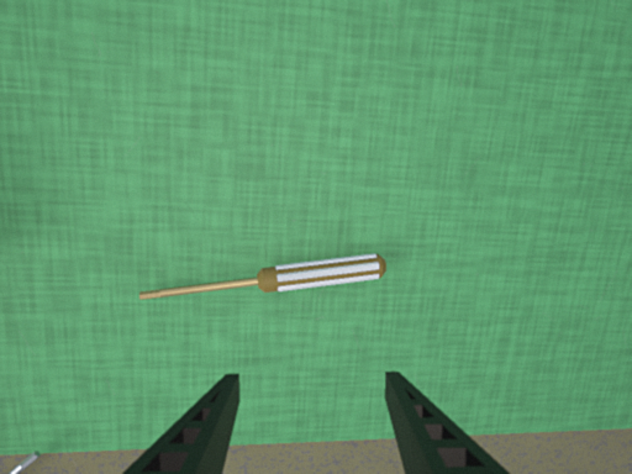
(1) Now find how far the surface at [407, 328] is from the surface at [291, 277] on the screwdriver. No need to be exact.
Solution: 0.08 m
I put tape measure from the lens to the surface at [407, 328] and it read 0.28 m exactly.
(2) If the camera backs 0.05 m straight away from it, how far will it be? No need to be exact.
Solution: 0.33 m
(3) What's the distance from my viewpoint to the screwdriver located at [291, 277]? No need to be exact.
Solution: 0.25 m
